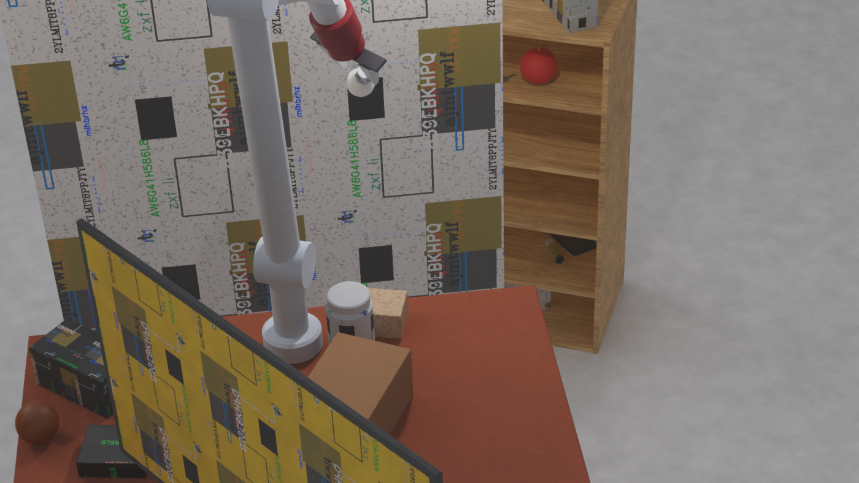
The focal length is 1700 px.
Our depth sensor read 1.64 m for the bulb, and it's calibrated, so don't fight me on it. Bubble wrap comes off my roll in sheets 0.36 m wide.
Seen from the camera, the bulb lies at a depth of 1.64 m.
